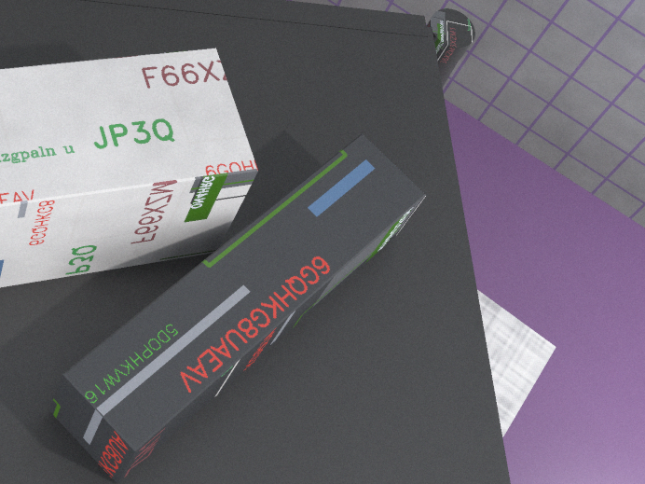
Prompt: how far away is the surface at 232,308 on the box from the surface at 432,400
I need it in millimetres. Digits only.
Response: 115

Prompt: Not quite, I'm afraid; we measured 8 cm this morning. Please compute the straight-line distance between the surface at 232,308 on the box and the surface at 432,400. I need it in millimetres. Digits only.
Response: 80

